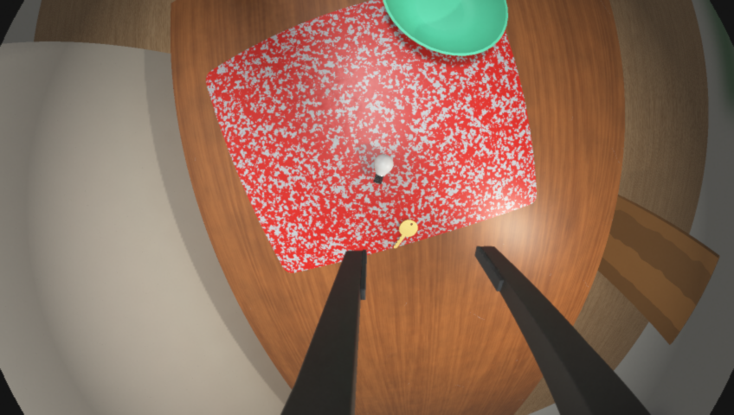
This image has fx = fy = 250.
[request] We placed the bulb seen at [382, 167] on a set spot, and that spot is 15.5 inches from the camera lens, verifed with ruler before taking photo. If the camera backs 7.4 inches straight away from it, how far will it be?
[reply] It works out to 22.9 inches.
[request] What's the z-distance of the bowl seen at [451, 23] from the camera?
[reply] That's 12.8 inches.
